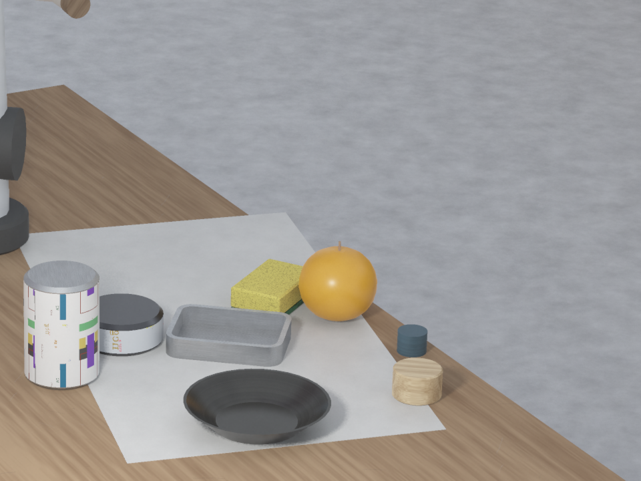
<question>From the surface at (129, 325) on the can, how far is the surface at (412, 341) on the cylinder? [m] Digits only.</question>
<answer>0.29</answer>
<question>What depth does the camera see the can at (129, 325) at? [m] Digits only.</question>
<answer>2.76</answer>
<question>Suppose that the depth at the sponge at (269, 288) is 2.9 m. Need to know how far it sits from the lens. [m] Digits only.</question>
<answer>2.9</answer>
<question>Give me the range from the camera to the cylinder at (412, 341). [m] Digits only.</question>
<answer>2.82</answer>
